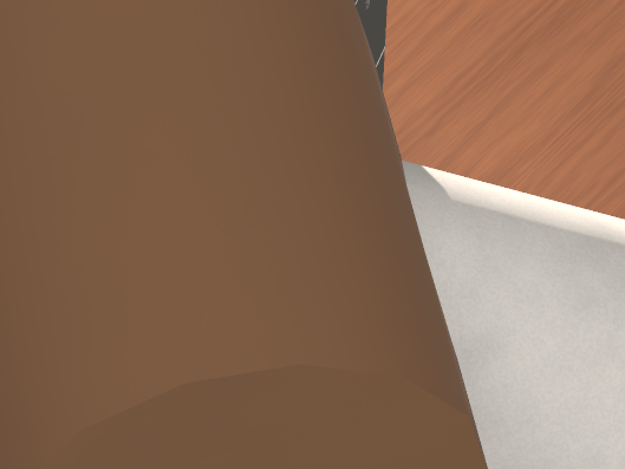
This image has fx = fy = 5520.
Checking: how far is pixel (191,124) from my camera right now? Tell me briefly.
It's roughly 1126 mm from the lens.
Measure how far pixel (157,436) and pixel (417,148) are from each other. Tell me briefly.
approx 1062 mm
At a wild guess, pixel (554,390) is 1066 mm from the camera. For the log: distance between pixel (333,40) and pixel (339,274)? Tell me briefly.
It comes to 70 mm.
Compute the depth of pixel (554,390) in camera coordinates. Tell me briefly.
About 1169 mm from the camera.
